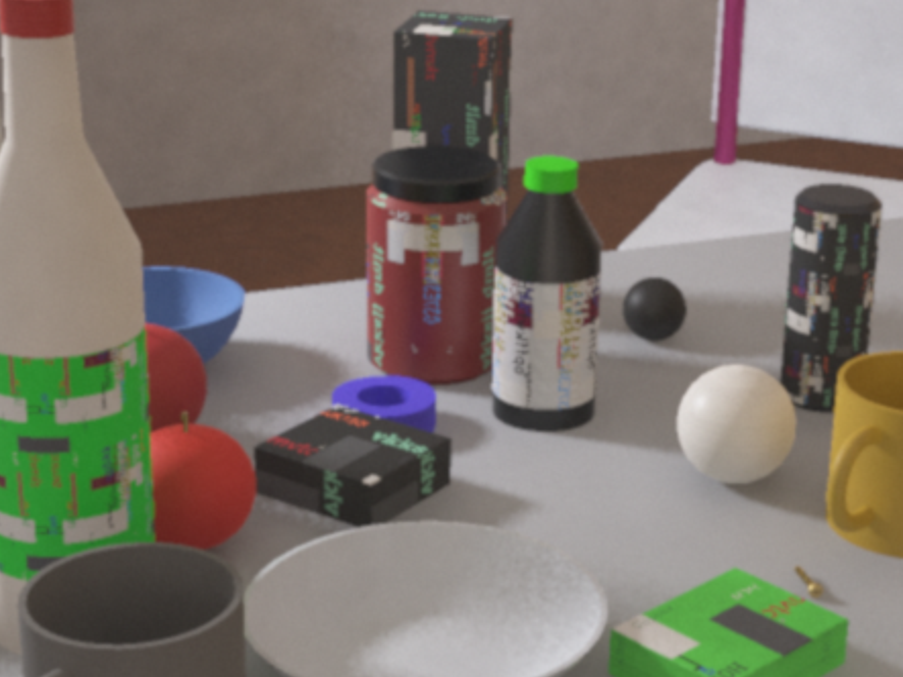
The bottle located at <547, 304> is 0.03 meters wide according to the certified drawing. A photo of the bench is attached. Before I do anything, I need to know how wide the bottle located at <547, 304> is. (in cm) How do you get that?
Real span = 3.0 cm (given)
No estimate is needed, so the answer is 3.0 cm.
